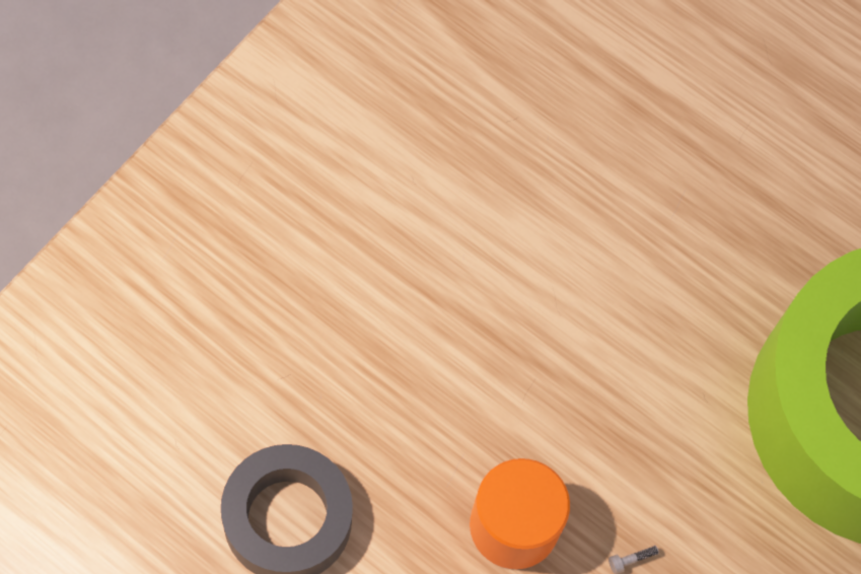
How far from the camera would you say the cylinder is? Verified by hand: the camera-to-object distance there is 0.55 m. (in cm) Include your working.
Depth = 55.0 cm (your figure)
Answer: 55.0 cm
